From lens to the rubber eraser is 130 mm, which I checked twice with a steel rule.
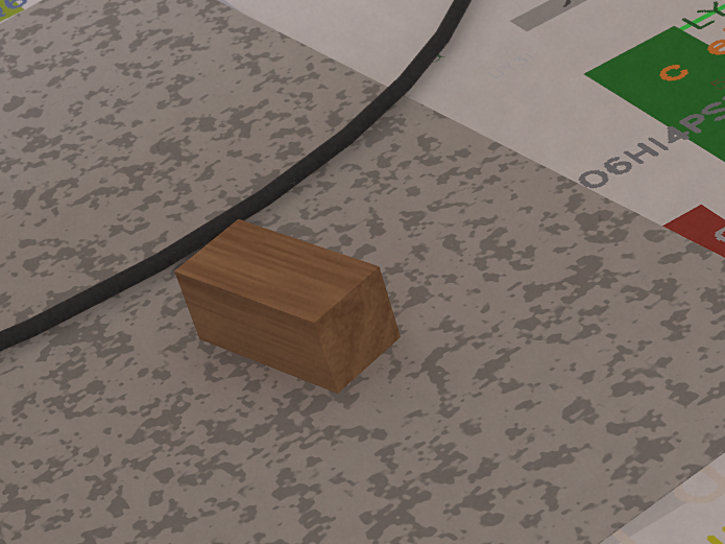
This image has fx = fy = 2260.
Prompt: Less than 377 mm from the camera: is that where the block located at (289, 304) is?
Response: nope

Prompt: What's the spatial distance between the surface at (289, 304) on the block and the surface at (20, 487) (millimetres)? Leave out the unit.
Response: 84

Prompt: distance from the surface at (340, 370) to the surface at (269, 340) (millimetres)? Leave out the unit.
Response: 22

